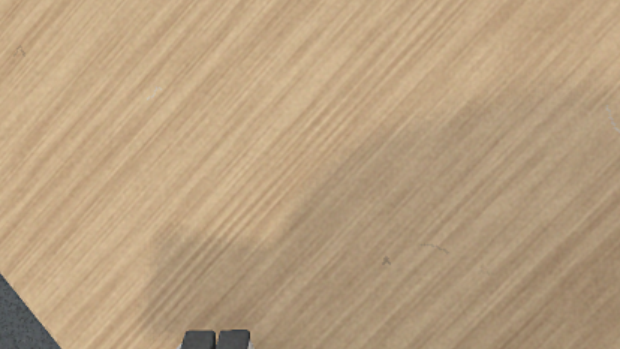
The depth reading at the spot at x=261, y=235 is 179 mm.
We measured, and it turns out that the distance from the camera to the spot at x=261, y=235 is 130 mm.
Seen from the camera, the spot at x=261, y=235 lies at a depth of 130 mm.
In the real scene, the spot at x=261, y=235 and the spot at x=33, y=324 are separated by 649 mm, point to point.
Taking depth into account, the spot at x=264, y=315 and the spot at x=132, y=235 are 34 mm apart.
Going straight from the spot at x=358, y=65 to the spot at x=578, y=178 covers 47 mm.
